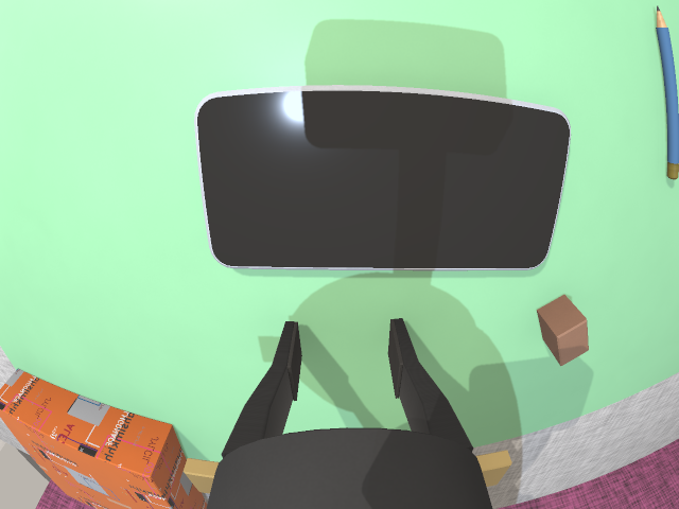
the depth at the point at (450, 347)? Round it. ~0.16m
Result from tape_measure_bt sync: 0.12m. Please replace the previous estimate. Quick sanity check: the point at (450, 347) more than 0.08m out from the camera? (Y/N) Y
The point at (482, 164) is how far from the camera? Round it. ~0.08m
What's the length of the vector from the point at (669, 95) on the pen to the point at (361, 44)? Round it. ~0.11m
